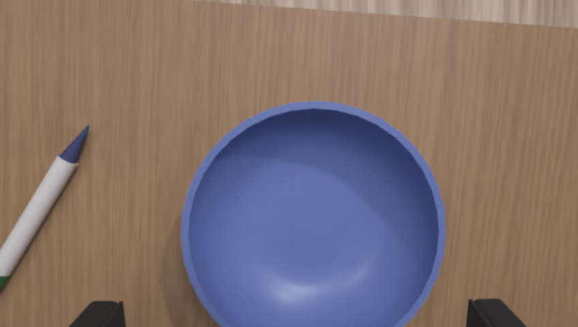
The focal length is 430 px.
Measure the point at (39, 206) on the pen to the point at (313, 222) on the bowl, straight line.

12.5 cm.

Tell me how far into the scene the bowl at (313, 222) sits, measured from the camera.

20.3 cm.

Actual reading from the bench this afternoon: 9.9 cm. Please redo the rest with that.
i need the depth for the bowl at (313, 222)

9.9 cm.

